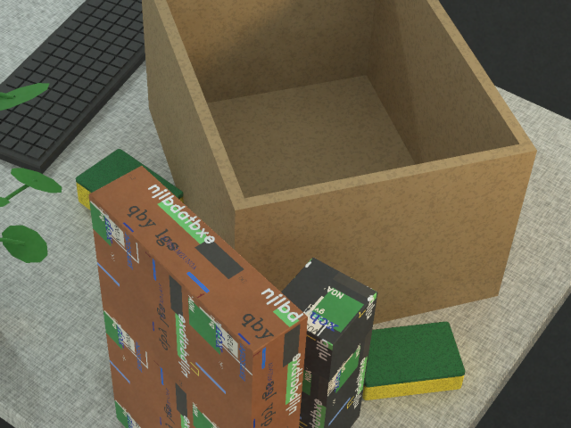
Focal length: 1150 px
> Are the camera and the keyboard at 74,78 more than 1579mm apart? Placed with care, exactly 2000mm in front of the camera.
yes
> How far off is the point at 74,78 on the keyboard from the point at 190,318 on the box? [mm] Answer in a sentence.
The point at 190,318 on the box and the point at 74,78 on the keyboard are 924mm apart.
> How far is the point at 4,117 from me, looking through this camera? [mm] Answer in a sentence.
The depth of the point at 4,117 is 1926mm.
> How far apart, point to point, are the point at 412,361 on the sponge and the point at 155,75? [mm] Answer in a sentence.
Measured in 3D, the distance from the point at 412,361 on the sponge to the point at 155,75 is 622mm.
